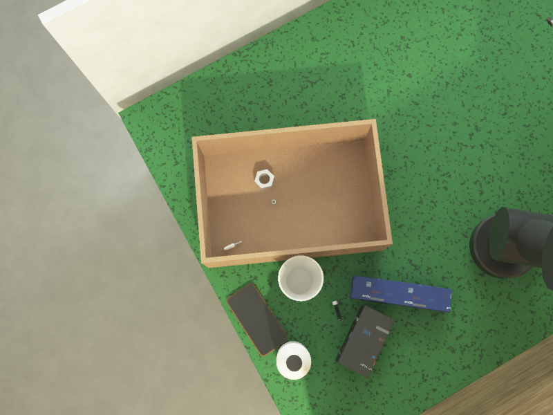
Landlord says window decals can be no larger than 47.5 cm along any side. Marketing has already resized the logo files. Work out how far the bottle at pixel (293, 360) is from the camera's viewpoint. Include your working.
True size: about 6.5 cm
Edges: (276, 360), (310, 360)
Apparent size = 310 - 276 = 34 px
Focal length: about 590 px
Distance = focal length * true size / apparent size = 590 * 6.5 / 34 = 112.8 cm
